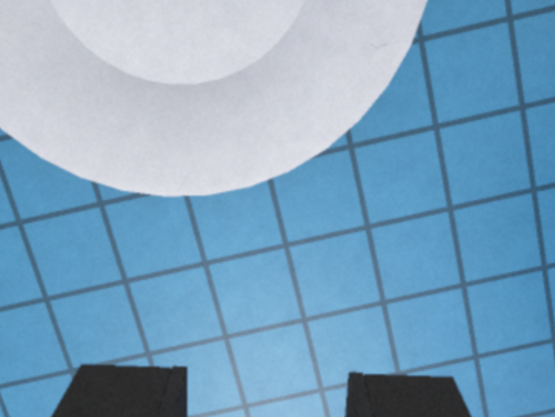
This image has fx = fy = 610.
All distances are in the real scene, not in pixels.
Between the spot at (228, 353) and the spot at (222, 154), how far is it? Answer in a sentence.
A straight line from the spot at (222, 154) to the spot at (228, 353) would be 7.3 centimeters long.
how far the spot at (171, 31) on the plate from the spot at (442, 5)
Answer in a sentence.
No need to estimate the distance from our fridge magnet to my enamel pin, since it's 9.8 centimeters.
The segment joining the spot at (171, 31) on the plate and the spot at (442, 5) has a length of 8.1 centimeters.
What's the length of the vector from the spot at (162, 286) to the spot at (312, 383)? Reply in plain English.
Straight-line distance, the spot at (162, 286) to the spot at (312, 383): 6.2 centimeters.
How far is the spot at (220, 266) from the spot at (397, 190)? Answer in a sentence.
The direct distance between the spot at (220, 266) and the spot at (397, 190) works out to 6.3 centimeters.
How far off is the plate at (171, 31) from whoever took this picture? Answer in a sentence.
The plate at (171, 31) has a depth from the camera of 17.9 centimeters.
